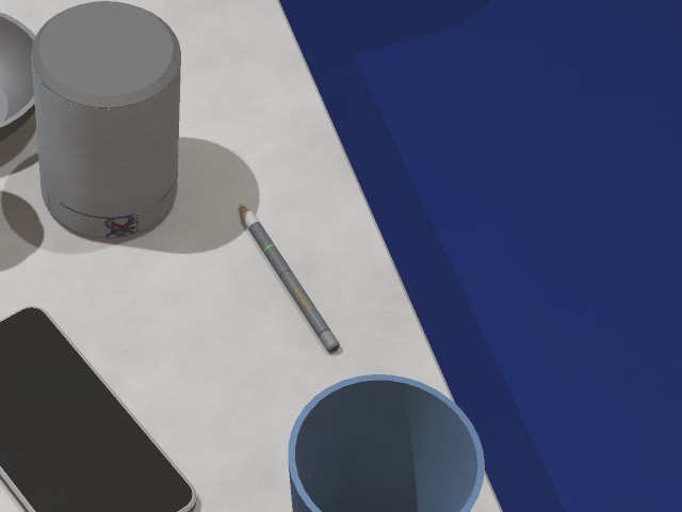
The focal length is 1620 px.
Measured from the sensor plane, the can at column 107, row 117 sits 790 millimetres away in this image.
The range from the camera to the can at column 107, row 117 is 790 millimetres.
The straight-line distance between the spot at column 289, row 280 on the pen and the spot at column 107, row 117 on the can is 134 millimetres.
